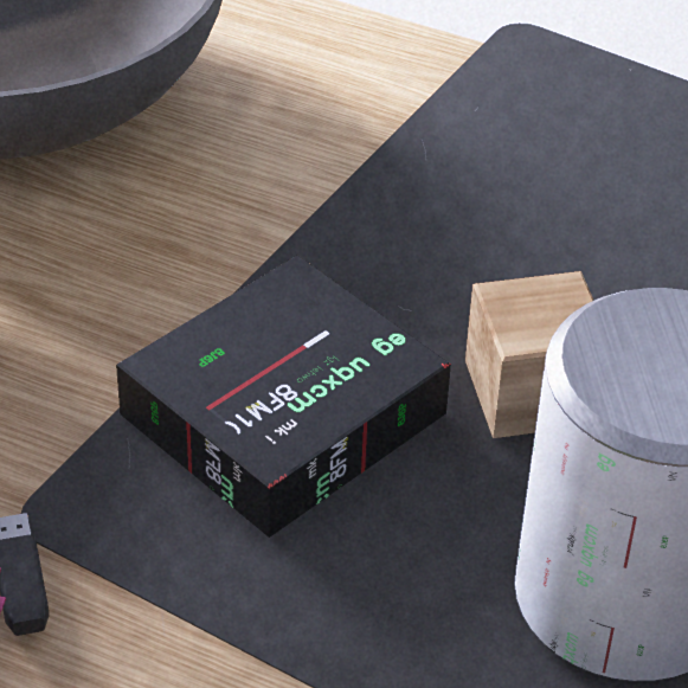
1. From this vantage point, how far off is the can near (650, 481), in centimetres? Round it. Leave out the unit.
55
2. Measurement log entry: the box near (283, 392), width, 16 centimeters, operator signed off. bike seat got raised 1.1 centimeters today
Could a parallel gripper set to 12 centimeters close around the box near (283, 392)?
No.
